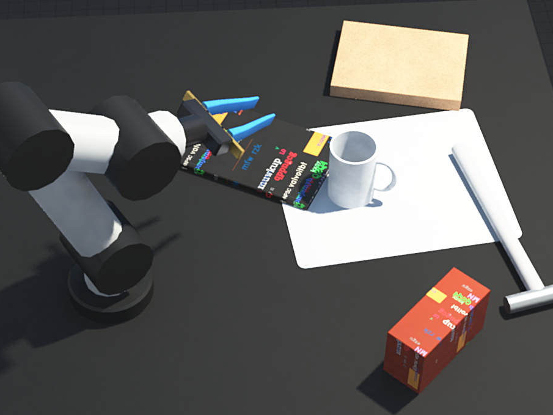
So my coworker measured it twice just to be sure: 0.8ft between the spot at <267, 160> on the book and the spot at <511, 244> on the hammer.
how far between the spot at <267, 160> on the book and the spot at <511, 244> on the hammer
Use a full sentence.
As the crow flies, the spot at <267, 160> on the book to the spot at <511, 244> on the hammer is 0.8ft.

